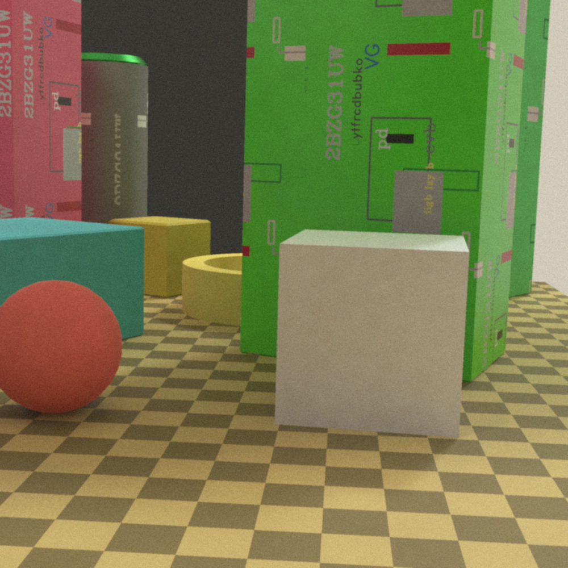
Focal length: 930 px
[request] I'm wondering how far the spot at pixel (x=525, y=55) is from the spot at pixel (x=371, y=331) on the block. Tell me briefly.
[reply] Just about 12.2 inches.
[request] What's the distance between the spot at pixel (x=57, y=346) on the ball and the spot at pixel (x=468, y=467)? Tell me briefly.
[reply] roughly 4.6 inches
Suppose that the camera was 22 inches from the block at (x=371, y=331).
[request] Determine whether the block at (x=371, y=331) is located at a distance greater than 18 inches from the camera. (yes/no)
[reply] Yes
